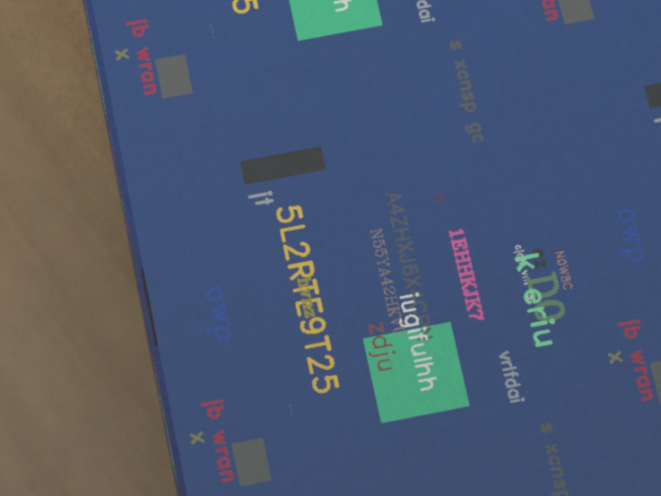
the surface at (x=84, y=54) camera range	50.9 cm
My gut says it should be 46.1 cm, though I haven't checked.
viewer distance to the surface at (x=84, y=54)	50.9 cm
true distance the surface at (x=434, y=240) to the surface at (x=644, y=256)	2.8 cm
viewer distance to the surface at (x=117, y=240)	49.7 cm
